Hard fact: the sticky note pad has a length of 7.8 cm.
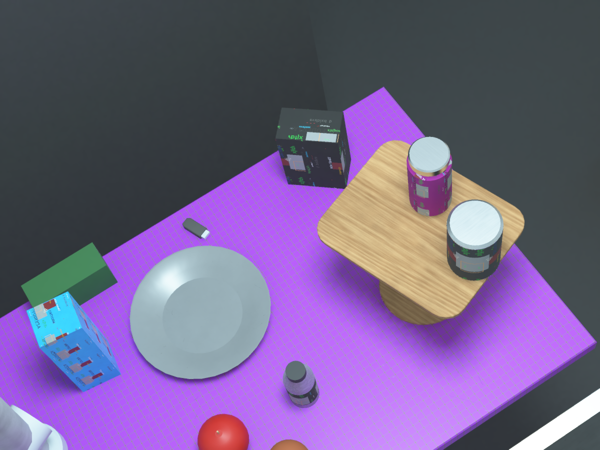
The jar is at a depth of 144 cm.
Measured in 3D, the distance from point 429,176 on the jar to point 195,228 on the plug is 52 cm.
